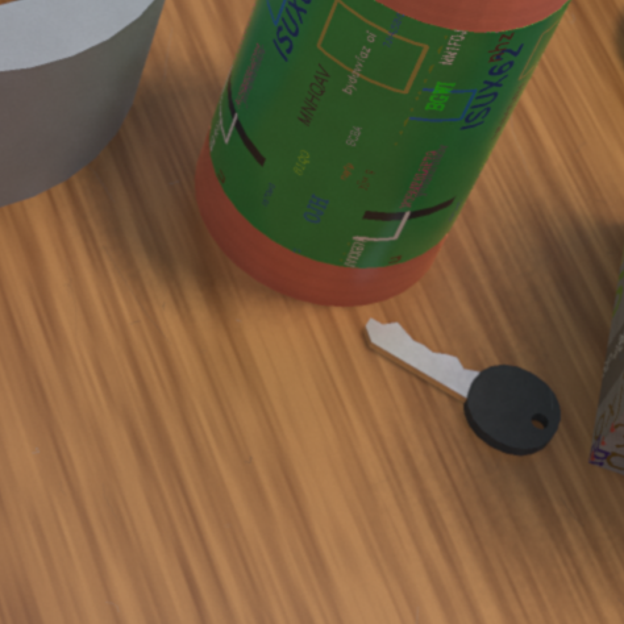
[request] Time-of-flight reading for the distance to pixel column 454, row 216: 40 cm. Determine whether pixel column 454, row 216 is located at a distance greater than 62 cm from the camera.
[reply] No
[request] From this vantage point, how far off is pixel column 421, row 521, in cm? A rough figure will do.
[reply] 38
